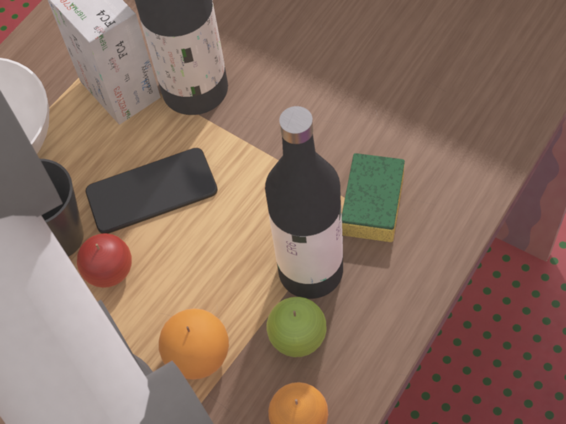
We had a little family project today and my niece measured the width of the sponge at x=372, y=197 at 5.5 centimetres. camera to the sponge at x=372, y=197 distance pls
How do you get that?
True size = 5.5 cm, as given
Edge pixels: (346, 193), (399, 201)
Size in pixels = sqrt((399 - 346)**2 + (201 - 193)**2) = 54 px
Focal length ~ 990 px
Distance = focal length * true size / size in pixels = 990 * 5.5 / 54 = 100.8 cm
